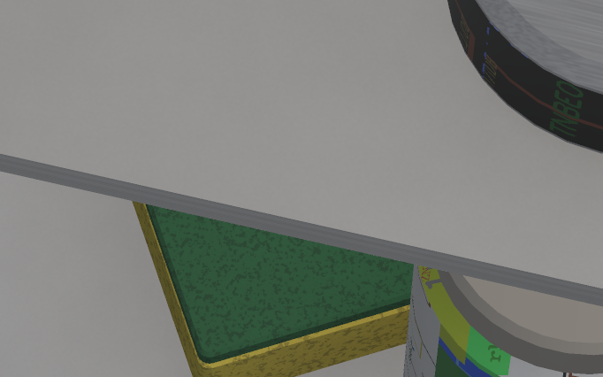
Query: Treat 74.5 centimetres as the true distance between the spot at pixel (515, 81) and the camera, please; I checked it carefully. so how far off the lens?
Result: 74.5 centimetres
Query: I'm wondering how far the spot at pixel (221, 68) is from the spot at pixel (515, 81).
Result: 5.5 centimetres
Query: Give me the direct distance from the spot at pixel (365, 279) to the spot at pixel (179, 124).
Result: 15.2 centimetres
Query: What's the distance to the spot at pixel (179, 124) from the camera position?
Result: 75.6 centimetres
